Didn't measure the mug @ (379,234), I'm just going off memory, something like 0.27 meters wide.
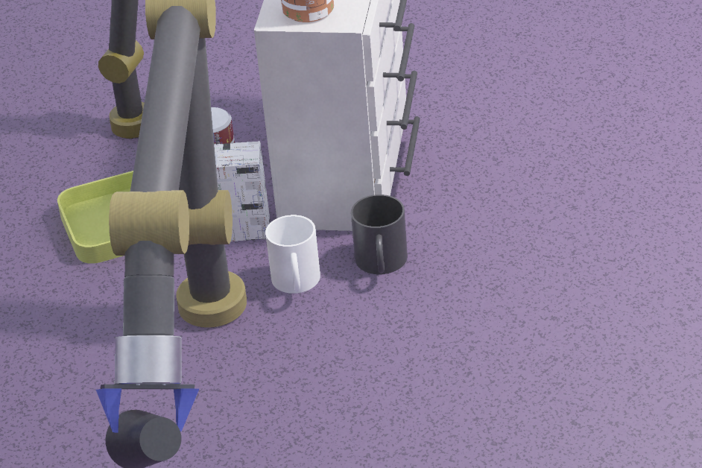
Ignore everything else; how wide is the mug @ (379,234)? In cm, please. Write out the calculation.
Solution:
Distance ≈ 292.1 cm
Edge pixels: (352, 236), (406, 232)
Apparent span = √((406 - 352)² + (236 - 232)²) = 54 px
Focal length ≈ 1830 px
Physical span = distance · apparent span / focal length = 292.1 · 54 / 1830 = 8.6 cm
